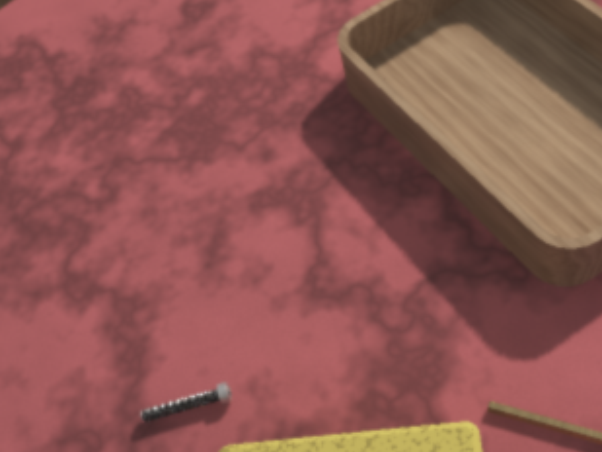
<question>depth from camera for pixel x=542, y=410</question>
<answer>21.4 cm</answer>
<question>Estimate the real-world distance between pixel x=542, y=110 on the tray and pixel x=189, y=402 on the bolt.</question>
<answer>15 cm</answer>
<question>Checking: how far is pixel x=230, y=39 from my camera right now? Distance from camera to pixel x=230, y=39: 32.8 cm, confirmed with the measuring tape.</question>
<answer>32.8 cm</answer>
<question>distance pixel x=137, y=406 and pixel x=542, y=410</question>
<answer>11.9 cm</answer>
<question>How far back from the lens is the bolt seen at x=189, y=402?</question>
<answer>23.3 cm</answer>
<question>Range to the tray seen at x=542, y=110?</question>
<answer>27 cm</answer>
